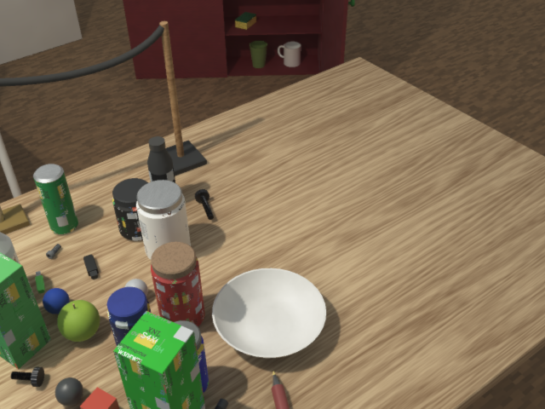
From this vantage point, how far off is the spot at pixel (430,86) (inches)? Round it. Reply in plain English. I'd say 111 inches.
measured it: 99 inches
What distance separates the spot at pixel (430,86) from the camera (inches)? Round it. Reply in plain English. 99 inches, as you mentioned.
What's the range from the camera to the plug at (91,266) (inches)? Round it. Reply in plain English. 38 inches.
